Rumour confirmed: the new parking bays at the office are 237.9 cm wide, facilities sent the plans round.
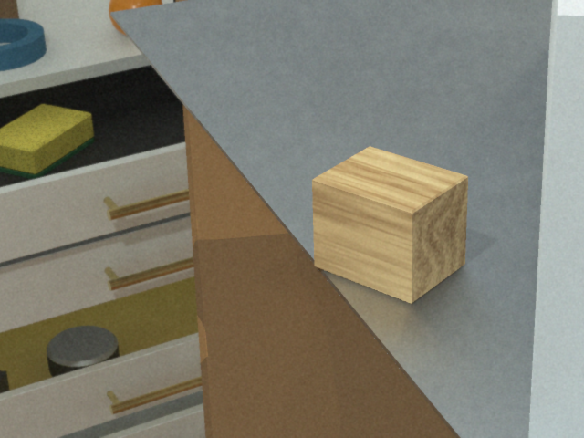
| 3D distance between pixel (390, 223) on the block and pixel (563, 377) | 8.7 cm. |
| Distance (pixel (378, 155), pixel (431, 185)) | 2.8 cm. |
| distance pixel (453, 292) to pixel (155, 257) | 94.1 cm. |
